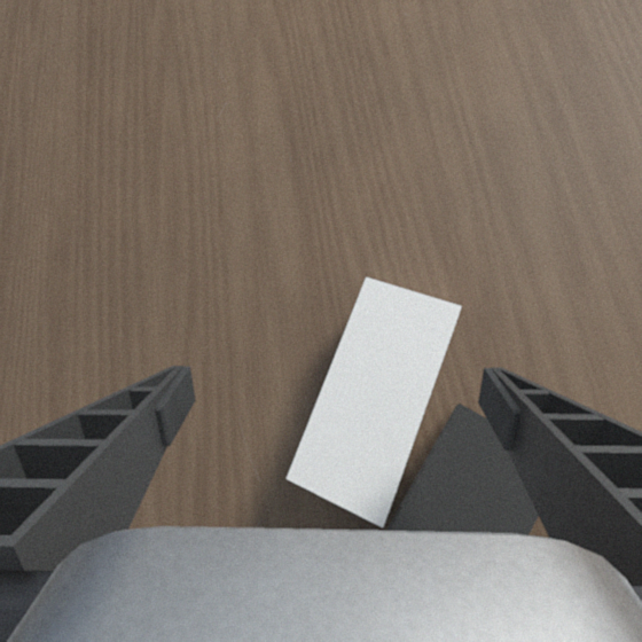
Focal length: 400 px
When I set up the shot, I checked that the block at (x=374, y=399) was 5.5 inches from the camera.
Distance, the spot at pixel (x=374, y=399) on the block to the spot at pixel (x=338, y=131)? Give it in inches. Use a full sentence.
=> Taking depth into account, the spot at pixel (x=374, y=399) on the block and the spot at pixel (x=338, y=131) are 5.3 inches apart.
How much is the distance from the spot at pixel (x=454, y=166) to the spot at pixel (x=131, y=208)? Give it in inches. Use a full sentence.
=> Measured point to point, the spot at pixel (x=454, y=166) and the spot at pixel (x=131, y=208) are 6.6 inches apart.
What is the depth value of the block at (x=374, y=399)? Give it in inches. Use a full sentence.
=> In camera coordinates, the block at (x=374, y=399) has a depth of 5.5 inches.
